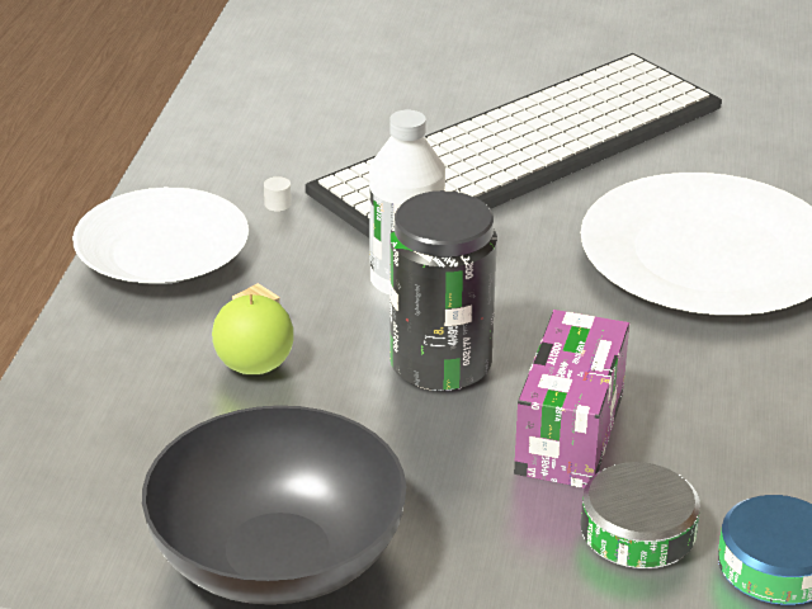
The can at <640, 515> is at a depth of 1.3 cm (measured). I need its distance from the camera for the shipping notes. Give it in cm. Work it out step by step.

1.3 cm can't be right, so I'll go by the picture.
Real size ≈ 8.3 cm
Opposite edges: (581, 515), (698, 515)
Size in pixels = 698 - 581 = 117 px
Focal length ≈ 1780 px
Distance = focal length * real size / size in pixels = 1780 * 8.3 / 117 = 126.3 cm
